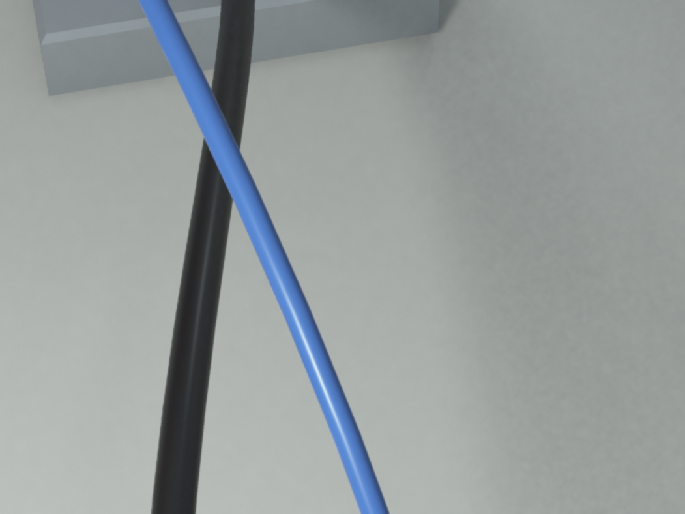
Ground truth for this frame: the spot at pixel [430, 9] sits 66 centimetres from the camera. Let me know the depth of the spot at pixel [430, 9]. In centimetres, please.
66 centimetres
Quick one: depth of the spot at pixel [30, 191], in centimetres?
64.8 centimetres
